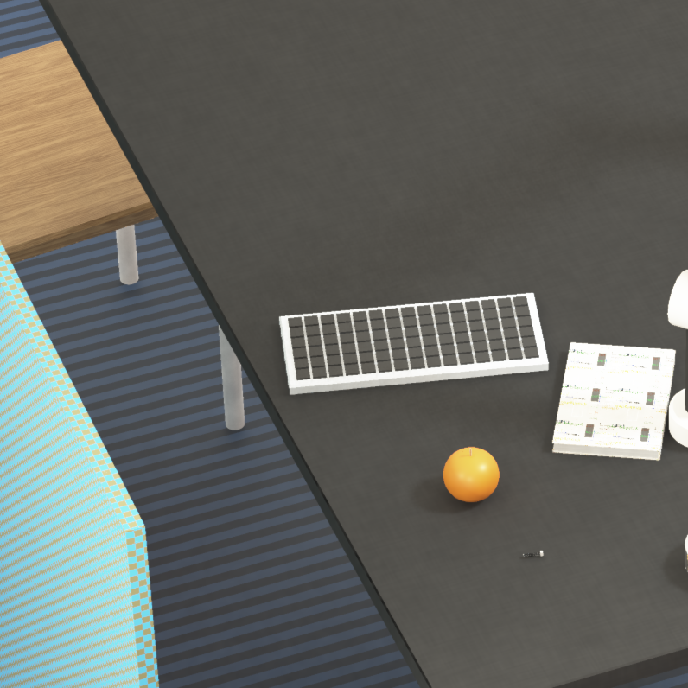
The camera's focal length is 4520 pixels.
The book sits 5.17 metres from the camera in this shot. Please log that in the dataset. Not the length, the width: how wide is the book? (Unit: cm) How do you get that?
Depth ≈ 517.0 cm (your figure)
Endpoints: (561, 397), (667, 405)
Apparent size = √((667 − 561)² + (405 − 397)²) = 106 px
Actual size = depth × apparent size ÷ focal length = 517.0 × 106 ÷ 4520 = 12.1 cm
